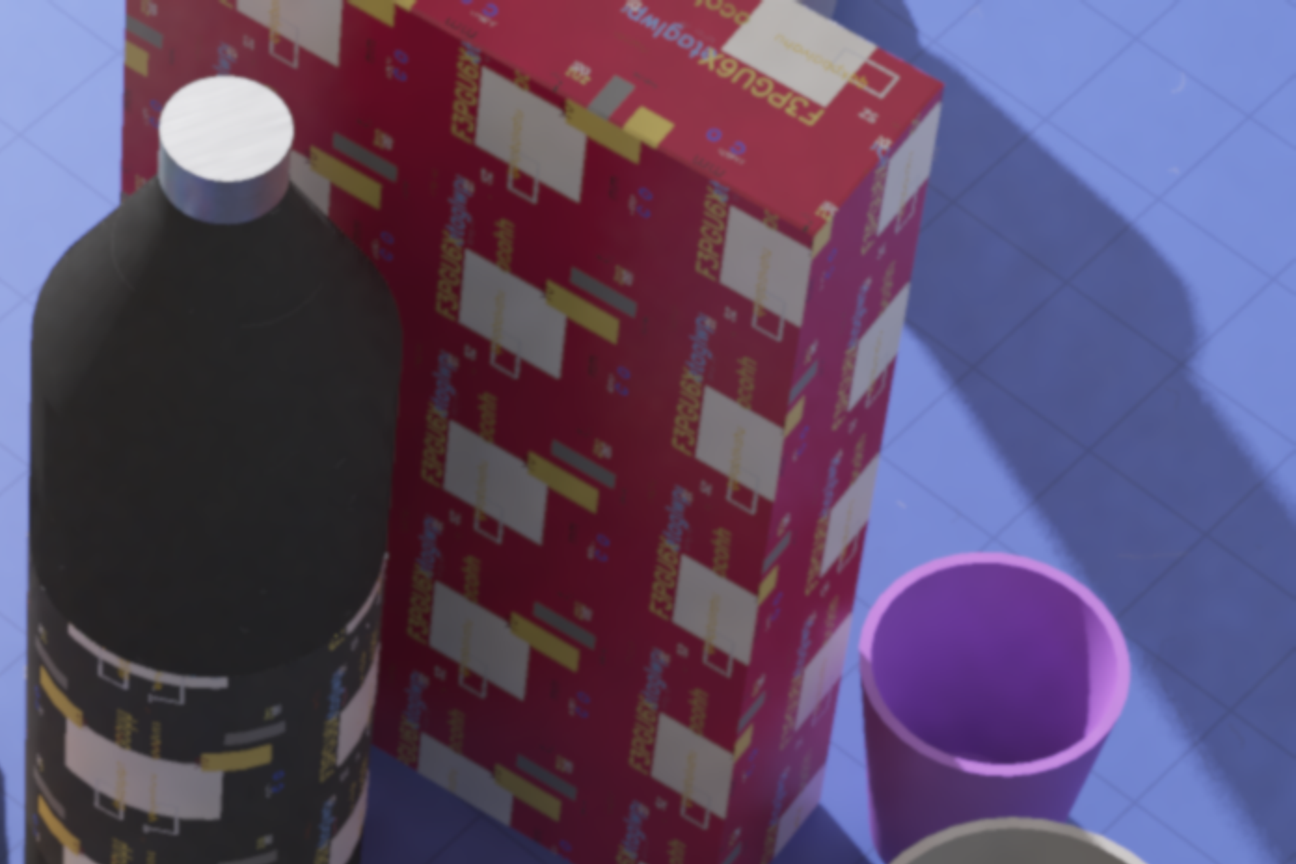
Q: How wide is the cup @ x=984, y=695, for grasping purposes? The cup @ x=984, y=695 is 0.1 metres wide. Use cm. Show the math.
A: Physical size ~ 10.0 cm (given)
There's nothing to calculate: the width is 10.0 cm.
